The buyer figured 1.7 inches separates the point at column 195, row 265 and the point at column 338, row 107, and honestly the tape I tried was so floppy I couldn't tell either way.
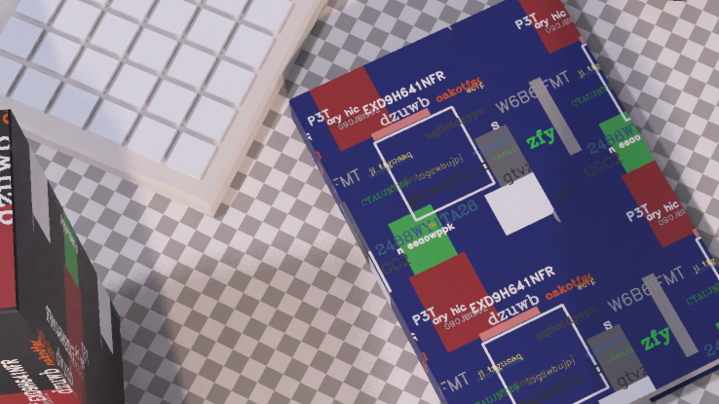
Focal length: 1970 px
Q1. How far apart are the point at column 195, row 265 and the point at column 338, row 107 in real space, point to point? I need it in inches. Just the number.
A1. 3.6

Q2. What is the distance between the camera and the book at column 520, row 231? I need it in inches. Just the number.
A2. 32.6

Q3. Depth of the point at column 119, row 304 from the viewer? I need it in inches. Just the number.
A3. 33.4

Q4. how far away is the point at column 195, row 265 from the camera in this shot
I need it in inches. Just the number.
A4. 33.6

